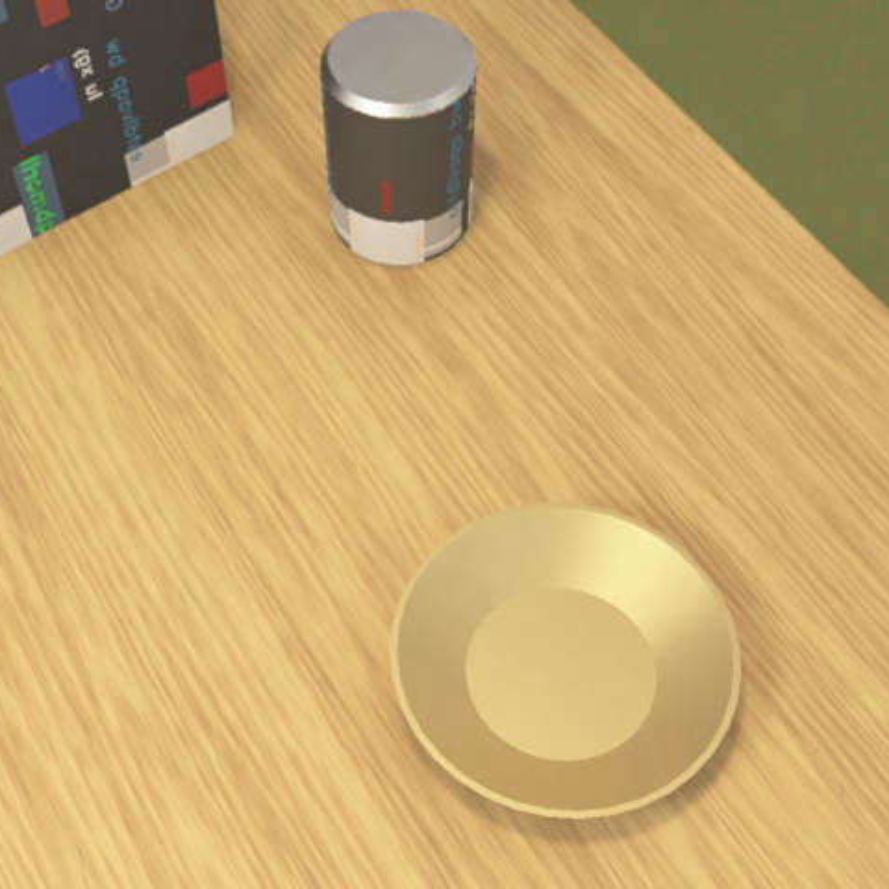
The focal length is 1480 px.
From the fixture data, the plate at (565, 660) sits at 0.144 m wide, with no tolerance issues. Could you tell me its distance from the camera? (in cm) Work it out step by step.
Actual size ≈ 14.4 cm (given)
Endpoints: (391, 660), (739, 660)
Size in pixels = 739 - 391 = 348 px
Distance = focal length * actual size / size in pixels = 1480 * 14.4 / 348 = 61.2 cm
